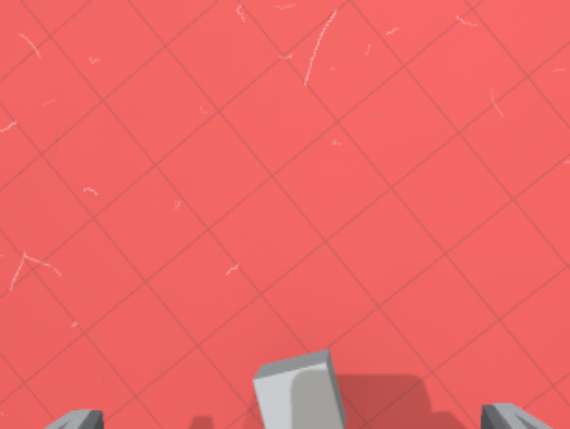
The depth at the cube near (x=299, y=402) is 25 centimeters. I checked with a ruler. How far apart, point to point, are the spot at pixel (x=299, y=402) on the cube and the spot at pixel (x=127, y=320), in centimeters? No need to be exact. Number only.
8
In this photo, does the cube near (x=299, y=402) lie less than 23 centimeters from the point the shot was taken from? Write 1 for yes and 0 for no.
0
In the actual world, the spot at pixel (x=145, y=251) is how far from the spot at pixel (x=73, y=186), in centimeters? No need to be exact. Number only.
4
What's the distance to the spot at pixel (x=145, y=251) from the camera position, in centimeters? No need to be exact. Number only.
28
